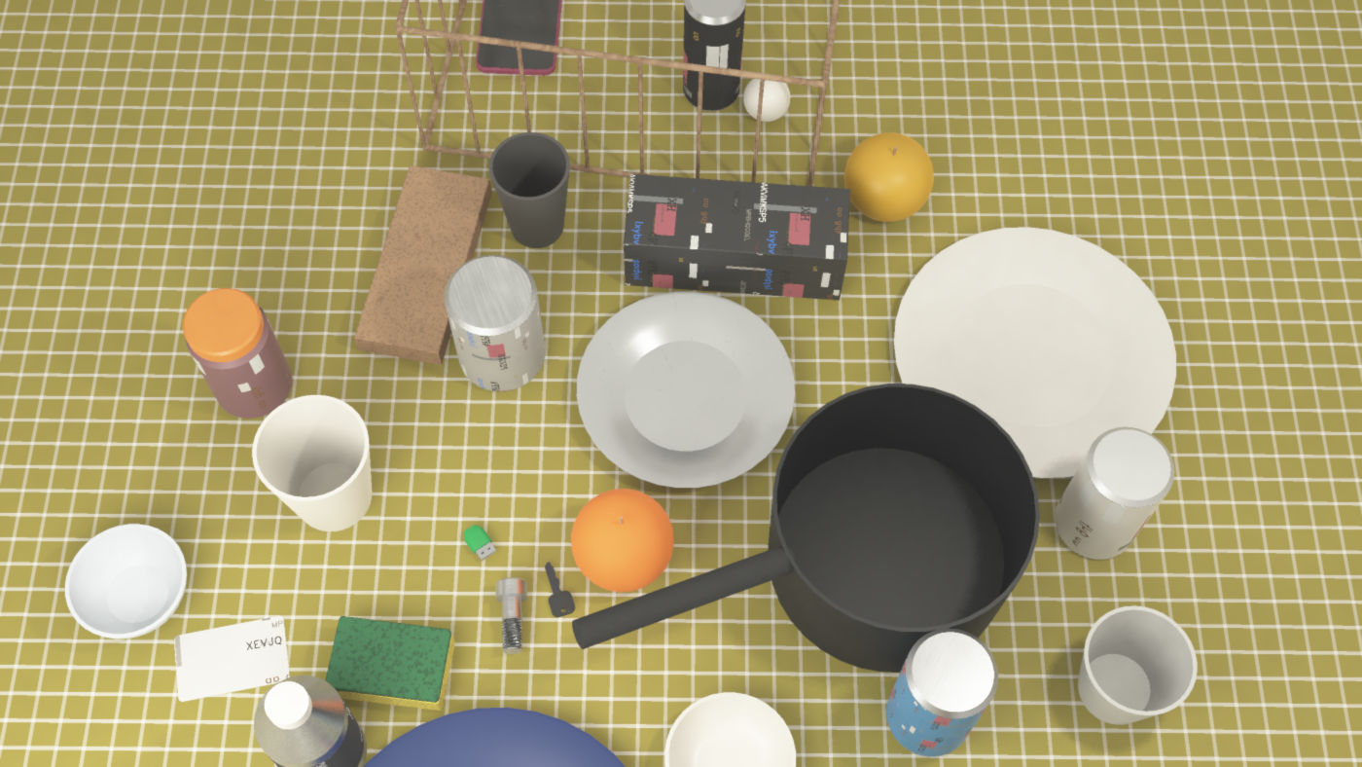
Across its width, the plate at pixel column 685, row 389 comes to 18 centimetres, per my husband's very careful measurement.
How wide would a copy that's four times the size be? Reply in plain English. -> Going by the figure you gave, it's 72 centimetres.
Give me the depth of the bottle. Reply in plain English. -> It's 113.8 centimetres away.
